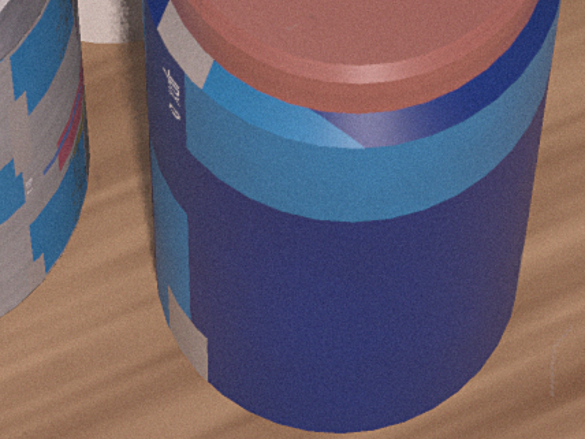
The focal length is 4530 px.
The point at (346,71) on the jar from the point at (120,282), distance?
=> 15.9 cm
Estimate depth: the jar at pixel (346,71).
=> 66.2 cm
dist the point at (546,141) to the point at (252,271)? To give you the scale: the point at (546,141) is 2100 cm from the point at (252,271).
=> About 10.6 cm, going by the photo. Is 2100 cm a typo?
